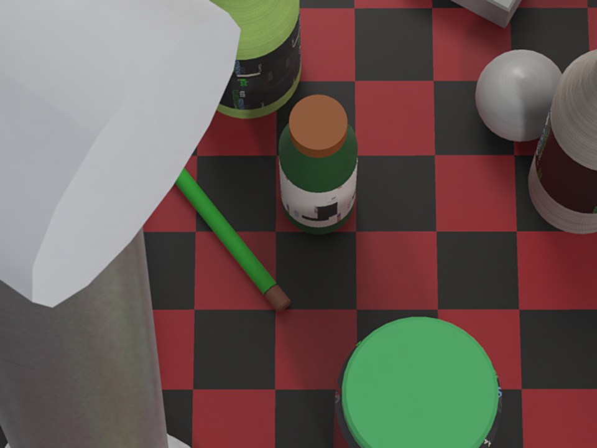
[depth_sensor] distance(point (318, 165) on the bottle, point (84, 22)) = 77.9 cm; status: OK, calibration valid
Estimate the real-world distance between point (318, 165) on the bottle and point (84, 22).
77.9 cm
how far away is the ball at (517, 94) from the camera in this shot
145.9 cm
